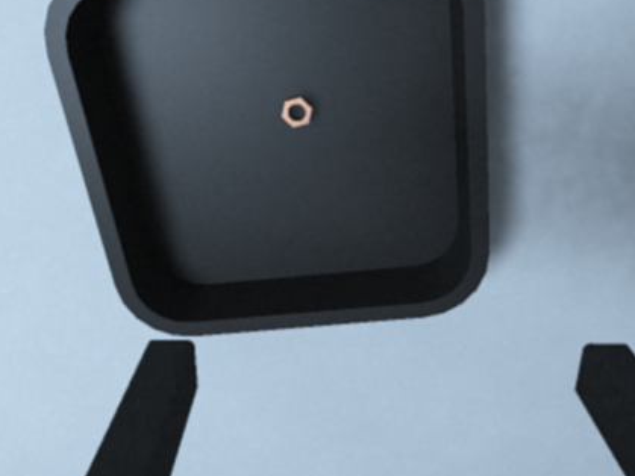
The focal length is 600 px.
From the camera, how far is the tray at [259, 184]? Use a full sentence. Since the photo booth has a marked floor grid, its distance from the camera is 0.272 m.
The tray at [259, 184] sits 0.272 m from the camera.
